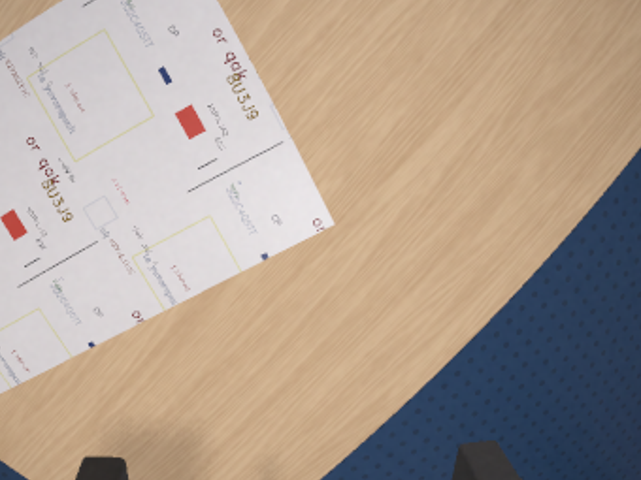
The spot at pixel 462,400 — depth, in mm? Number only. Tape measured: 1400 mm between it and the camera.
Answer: 1400
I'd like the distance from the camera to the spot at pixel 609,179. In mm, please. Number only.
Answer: 416
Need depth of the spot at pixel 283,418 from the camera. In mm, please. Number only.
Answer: 425
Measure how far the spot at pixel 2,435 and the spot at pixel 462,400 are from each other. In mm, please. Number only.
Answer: 1205
